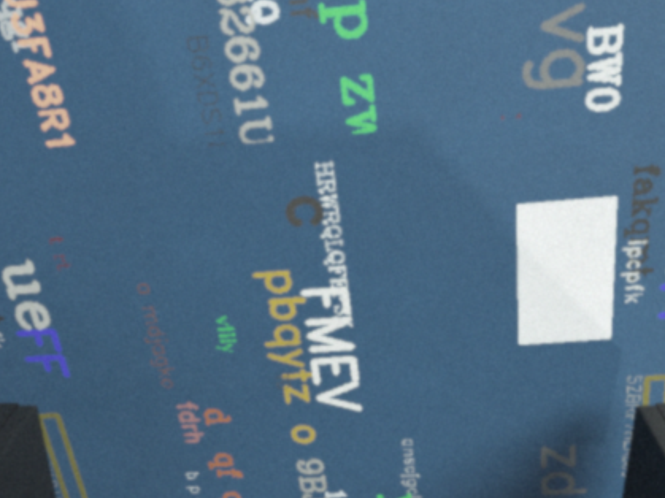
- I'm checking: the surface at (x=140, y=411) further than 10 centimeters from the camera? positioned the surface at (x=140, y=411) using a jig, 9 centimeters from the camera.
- no
